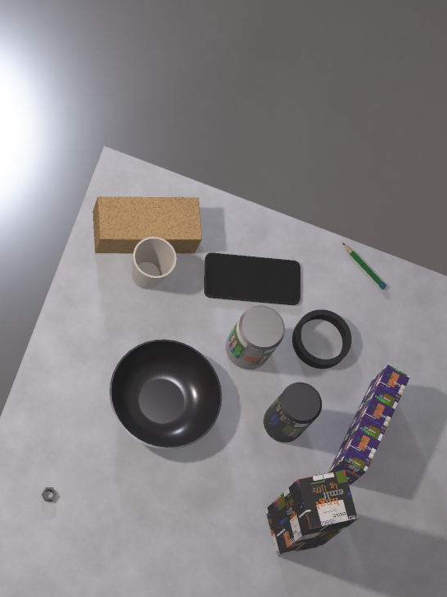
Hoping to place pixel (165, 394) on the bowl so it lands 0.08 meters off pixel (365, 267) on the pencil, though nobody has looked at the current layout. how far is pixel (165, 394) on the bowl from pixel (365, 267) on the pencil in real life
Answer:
Around 0.41 meters
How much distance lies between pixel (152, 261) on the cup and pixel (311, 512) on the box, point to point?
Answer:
Around 0.53 meters
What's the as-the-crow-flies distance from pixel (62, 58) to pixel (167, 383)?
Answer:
Around 1.3 meters
